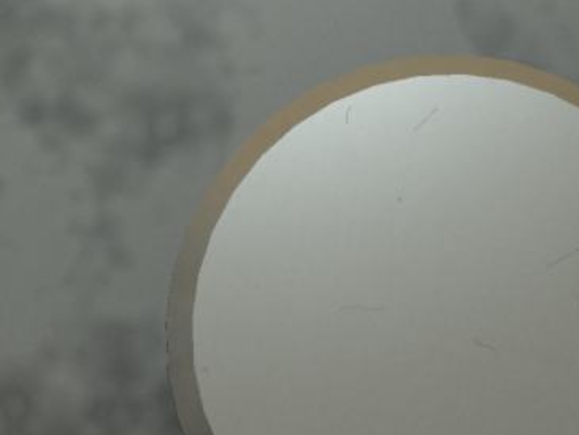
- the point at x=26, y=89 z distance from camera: 327 millimeters
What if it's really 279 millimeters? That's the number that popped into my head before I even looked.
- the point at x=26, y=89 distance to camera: 327 millimeters
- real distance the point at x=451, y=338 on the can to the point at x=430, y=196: 21 millimeters
